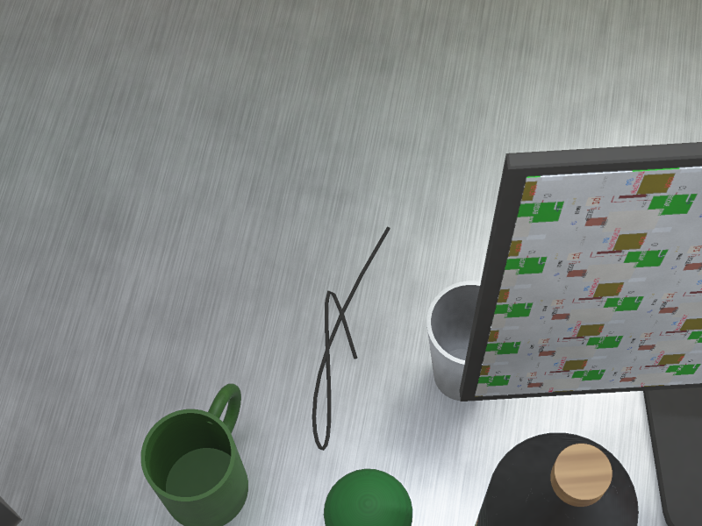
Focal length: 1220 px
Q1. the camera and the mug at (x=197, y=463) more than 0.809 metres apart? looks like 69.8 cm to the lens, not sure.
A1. yep

